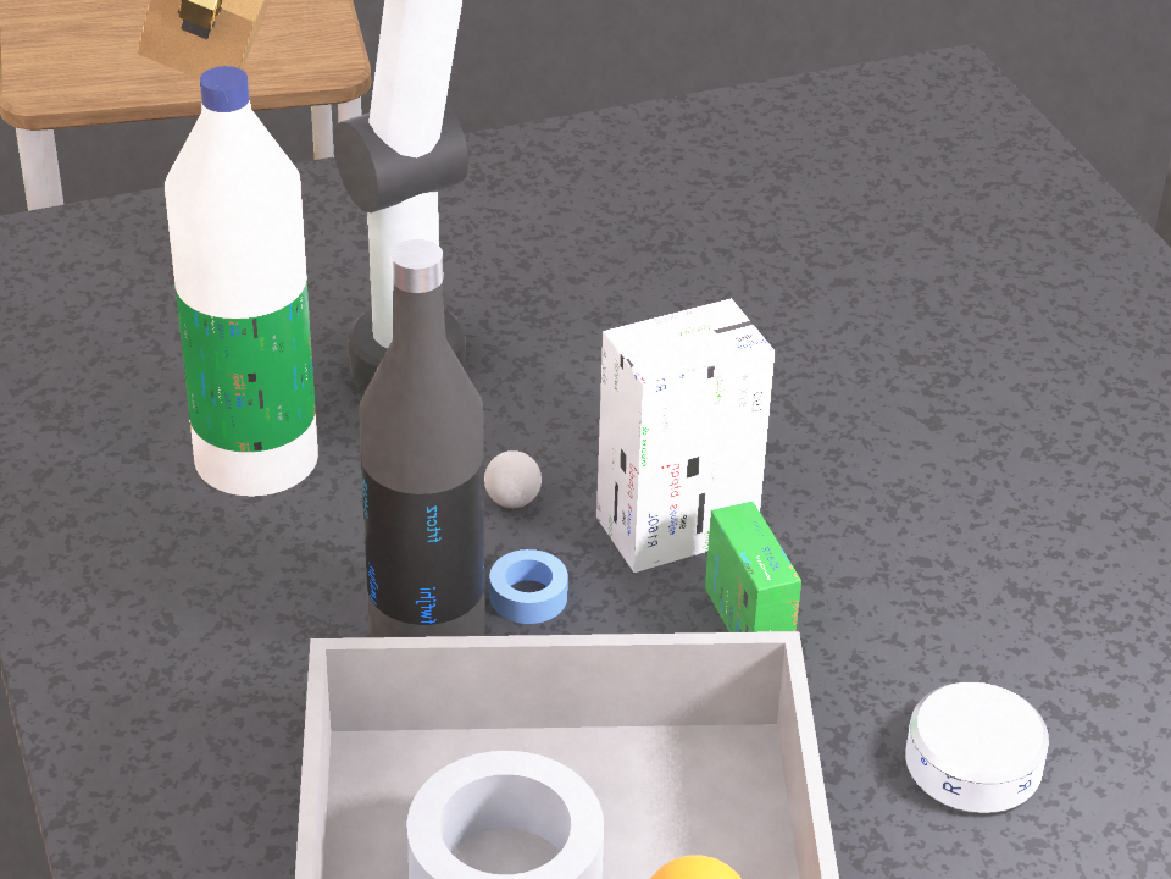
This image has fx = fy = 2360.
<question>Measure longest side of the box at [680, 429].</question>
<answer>about 0.6 ft</answer>
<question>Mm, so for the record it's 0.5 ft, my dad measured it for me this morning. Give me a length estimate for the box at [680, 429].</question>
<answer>0.5 ft</answer>
